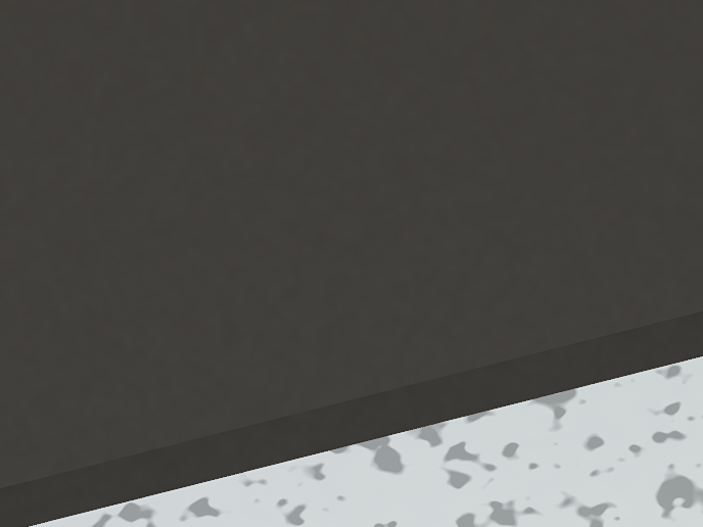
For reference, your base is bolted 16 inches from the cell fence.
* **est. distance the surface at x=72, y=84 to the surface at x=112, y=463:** 3.3 inches
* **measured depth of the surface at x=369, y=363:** 31.3 inches
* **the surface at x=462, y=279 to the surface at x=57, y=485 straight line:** 3.2 inches
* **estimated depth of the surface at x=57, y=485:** 31.5 inches
